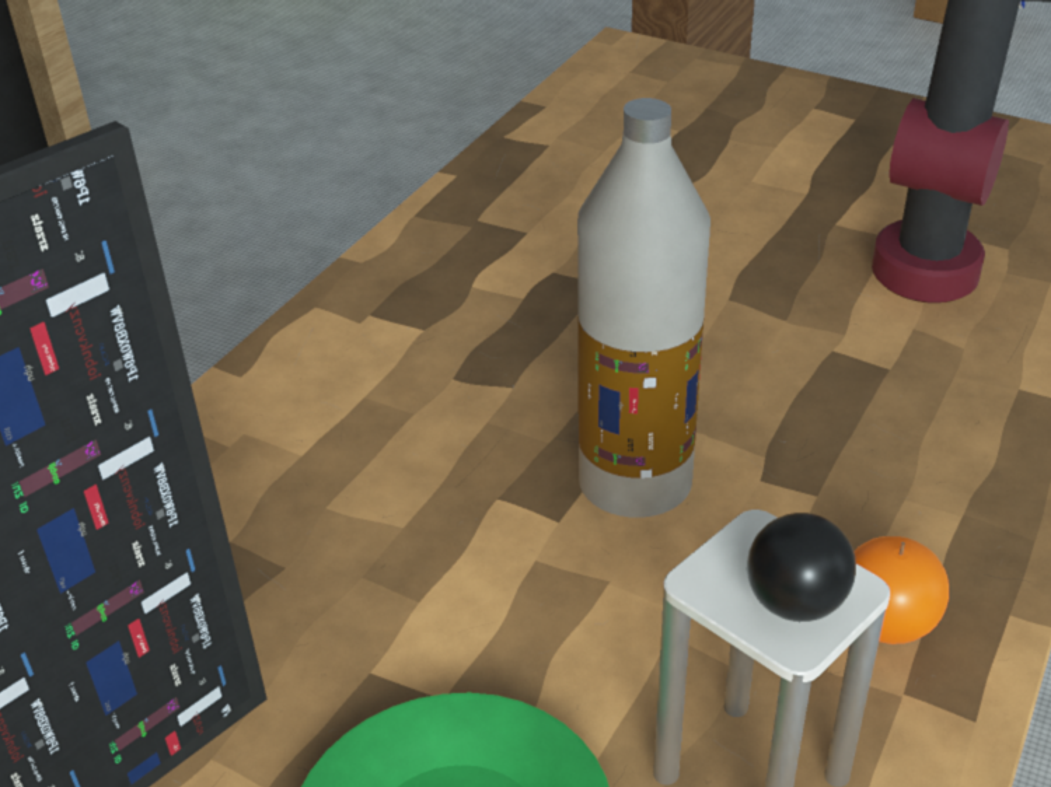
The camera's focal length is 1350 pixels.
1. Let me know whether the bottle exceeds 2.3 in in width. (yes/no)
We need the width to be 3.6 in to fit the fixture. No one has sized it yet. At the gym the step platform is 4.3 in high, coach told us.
yes
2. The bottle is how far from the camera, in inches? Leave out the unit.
35.3
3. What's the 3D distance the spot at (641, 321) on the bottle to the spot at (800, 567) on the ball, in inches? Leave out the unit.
10.9
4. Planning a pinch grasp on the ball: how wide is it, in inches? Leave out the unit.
2.1
